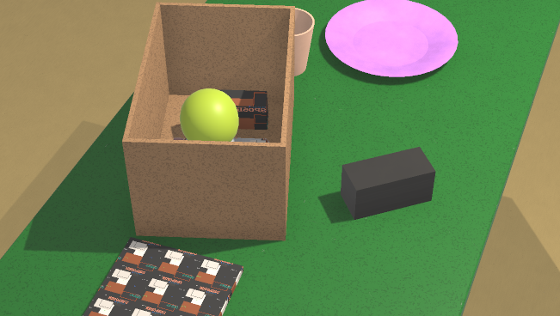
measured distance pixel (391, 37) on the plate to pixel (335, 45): 0.1 meters
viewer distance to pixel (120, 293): 1.25 meters
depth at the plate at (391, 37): 1.65 meters
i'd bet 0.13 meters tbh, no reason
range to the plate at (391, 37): 1.65 meters
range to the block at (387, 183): 1.33 meters
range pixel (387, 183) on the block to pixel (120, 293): 0.38 meters
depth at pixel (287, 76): 1.31 meters
